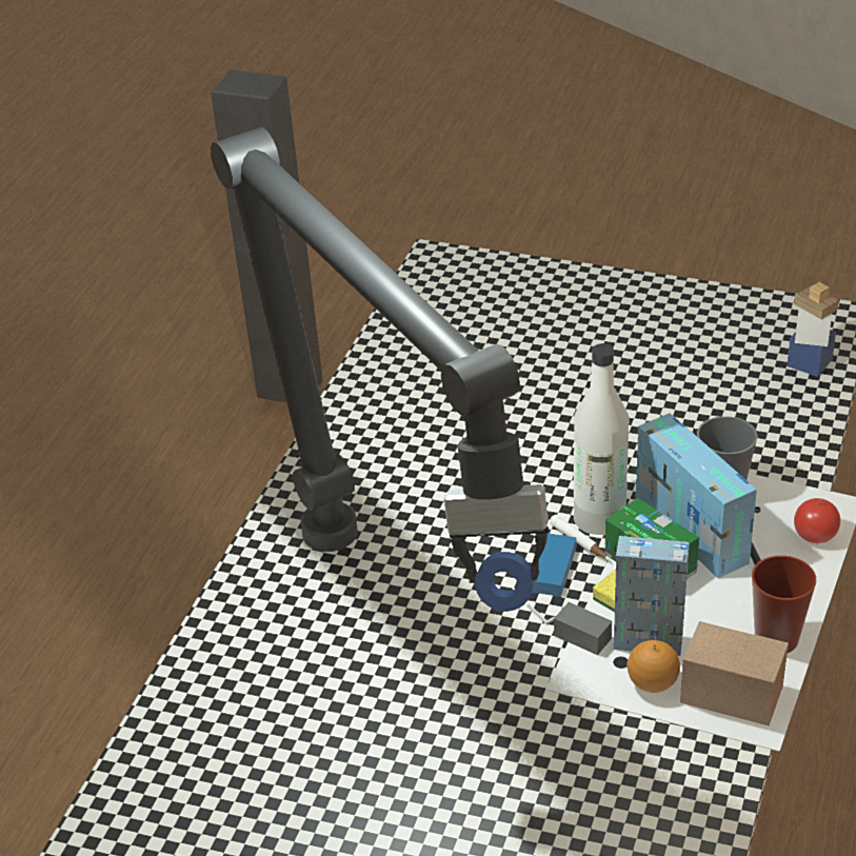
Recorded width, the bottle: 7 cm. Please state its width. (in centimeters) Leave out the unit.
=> 7
